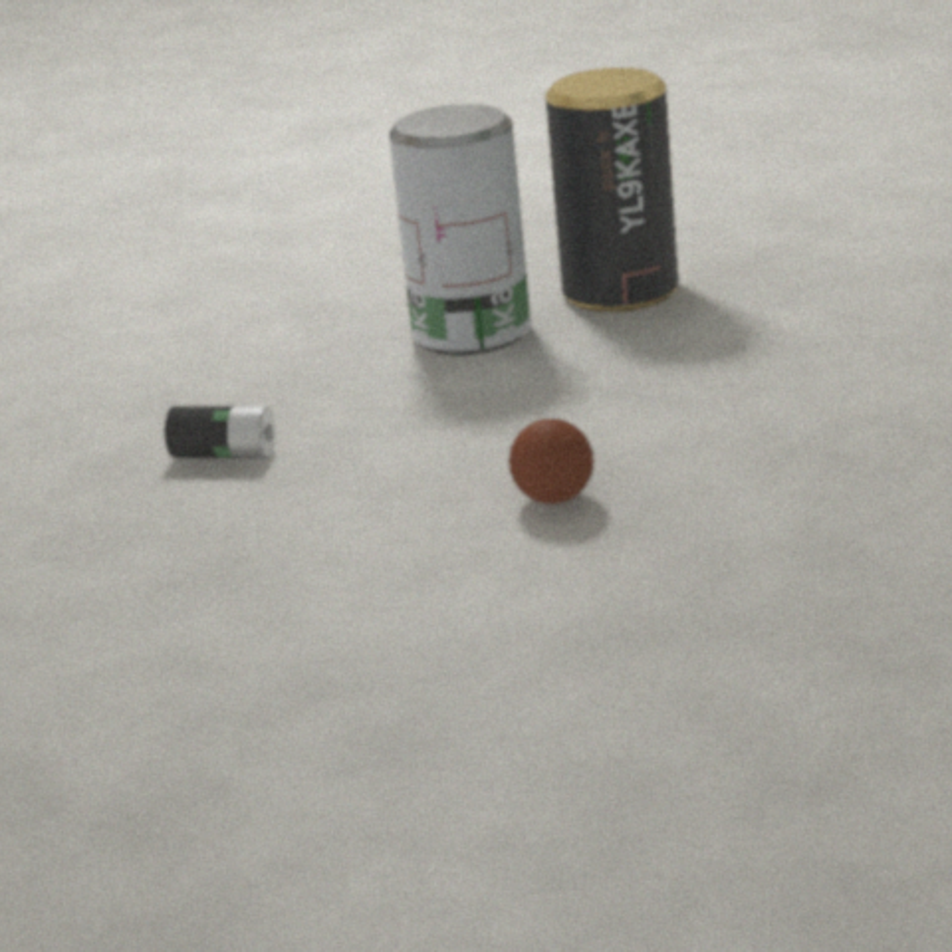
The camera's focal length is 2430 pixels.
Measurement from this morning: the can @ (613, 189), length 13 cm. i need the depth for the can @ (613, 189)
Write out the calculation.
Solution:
True size: about 13.0 cm, as given
Opposite edges: (604, 68), (620, 311)
Apparent size = sqrt((620 - 604)^2 + (311 - 68)^2) = 244 px
Distance = focal length * true size / apparent size = 2430 * 13.0 / 244 = 129.5 cm
